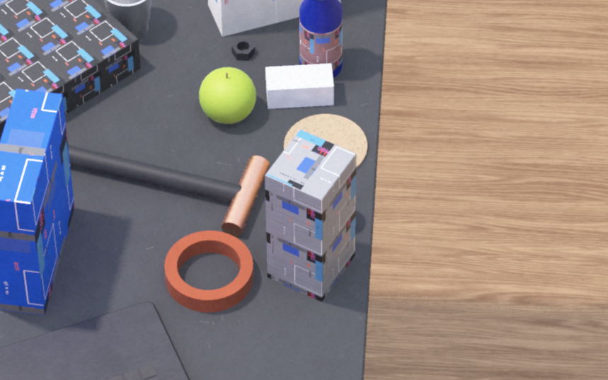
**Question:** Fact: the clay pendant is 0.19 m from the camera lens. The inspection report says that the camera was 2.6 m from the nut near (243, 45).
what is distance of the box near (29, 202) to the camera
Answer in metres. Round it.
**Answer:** 2.3

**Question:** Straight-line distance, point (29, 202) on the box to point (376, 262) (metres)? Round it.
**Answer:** 0.9

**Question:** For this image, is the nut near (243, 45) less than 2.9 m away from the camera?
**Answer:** yes

